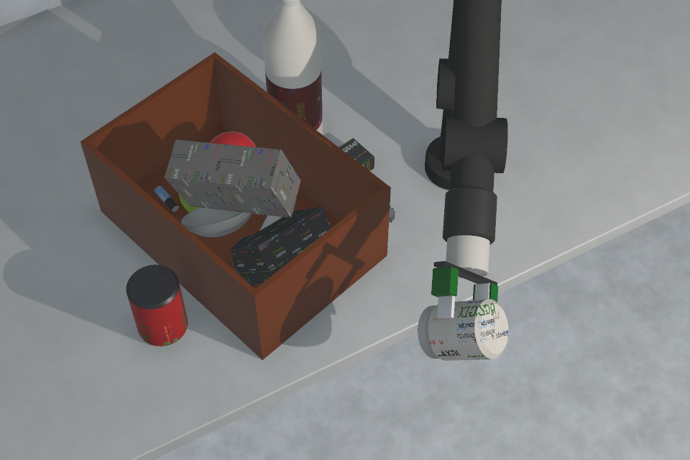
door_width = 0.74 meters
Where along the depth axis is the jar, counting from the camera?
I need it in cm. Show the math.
Real span ≈ 7.3 cm
Edges: (462, 301), (464, 359)
Span in the image = √((464 − 462)² + (359 − 301)²) = 58 px
Focal length ≈ 1090 px
Depth = focal length × real span ÷ span in the image = 1090 × 7.3 ÷ 58 = 137.2 cm
